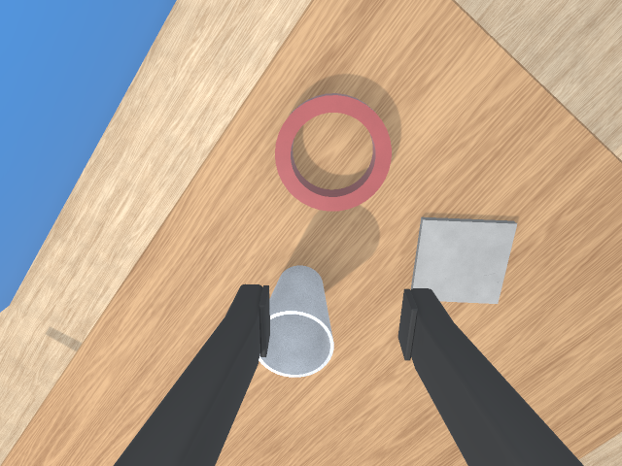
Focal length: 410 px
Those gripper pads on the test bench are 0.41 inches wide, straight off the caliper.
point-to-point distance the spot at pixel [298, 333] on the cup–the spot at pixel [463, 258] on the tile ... 7 inches
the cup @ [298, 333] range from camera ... 16 inches
